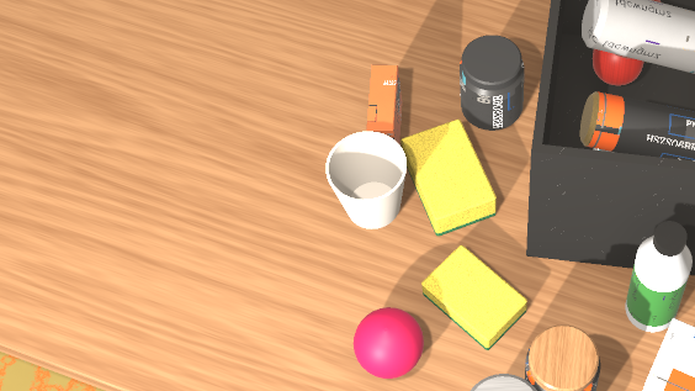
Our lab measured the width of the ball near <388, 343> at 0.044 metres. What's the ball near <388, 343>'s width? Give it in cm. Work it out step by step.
Real span = 4.4 cm (from the question)
So the width is 4.4 cm.
